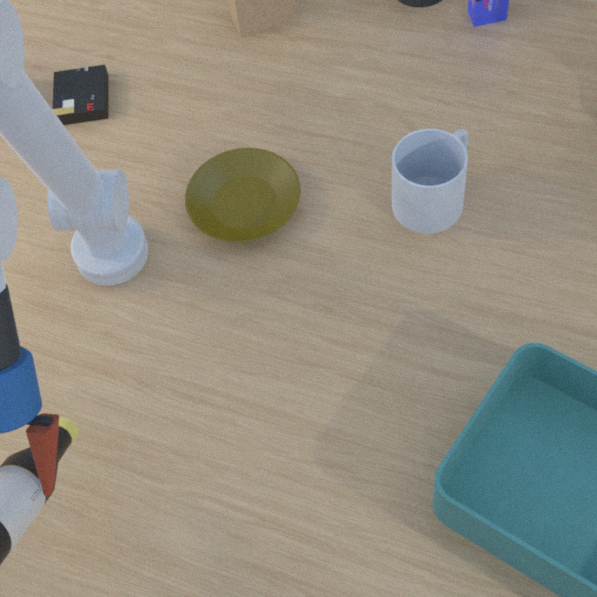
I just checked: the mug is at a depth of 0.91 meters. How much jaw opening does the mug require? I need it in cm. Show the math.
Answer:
Depth ≈ 91.0 cm (given)
Endpoints: (392, 180), (465, 181)
Size in pixels = √((465 - 392)² + (181 - 180)²) = 73 px
Focal length ≈ 1030 px
Real size = depth · size in pixels / focal length = 91.0 · 73 / 1030 = 6.4 cm
